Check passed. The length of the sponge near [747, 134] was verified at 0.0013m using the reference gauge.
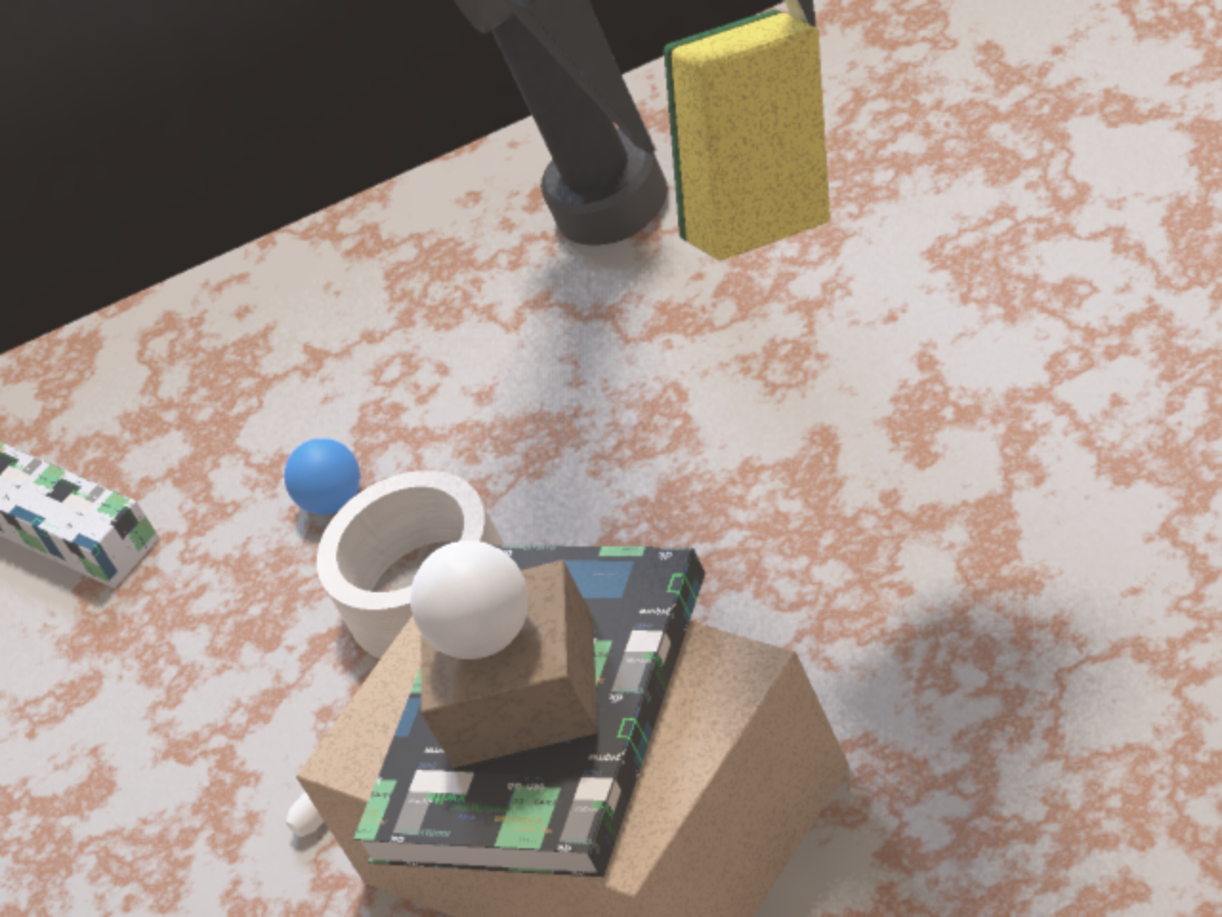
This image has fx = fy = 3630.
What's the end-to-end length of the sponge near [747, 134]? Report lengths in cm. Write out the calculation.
0.0013m can't be right, so I'll go by the picture.
Depth ~ 176.4 cm
Endpoints: (739, 22), (758, 247)
Size in the image = sqrt((758 - 739)**2 + (247 - 22)**2) = 226 px
Real size = depth * size in the image / focal length = 176.4 * 226 / 3630 = 11.0 cm
